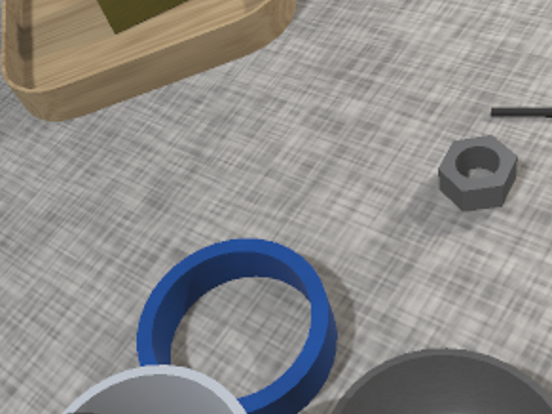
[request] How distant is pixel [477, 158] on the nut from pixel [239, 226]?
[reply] Estimated: 12.7 centimetres.
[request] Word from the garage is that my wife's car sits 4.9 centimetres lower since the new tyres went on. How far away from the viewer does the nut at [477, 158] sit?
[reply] The camera is 34.8 centimetres from the nut at [477, 158].
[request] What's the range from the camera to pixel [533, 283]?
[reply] Around 30.8 centimetres.
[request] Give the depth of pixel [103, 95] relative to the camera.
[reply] That's 45 centimetres.
